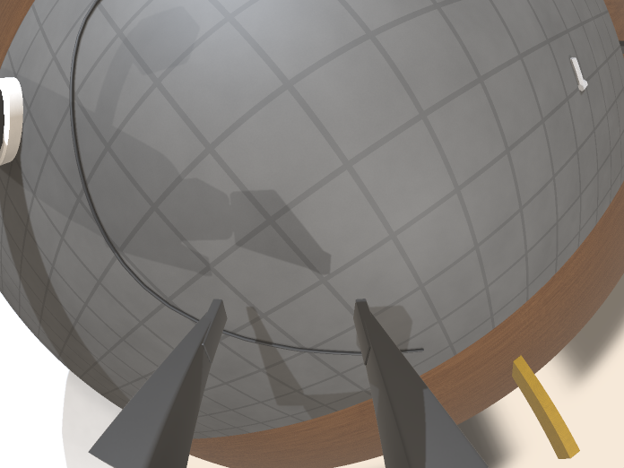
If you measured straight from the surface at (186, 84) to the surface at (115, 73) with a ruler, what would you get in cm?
6
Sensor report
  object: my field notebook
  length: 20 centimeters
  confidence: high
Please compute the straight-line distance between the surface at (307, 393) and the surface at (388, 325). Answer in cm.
13.3
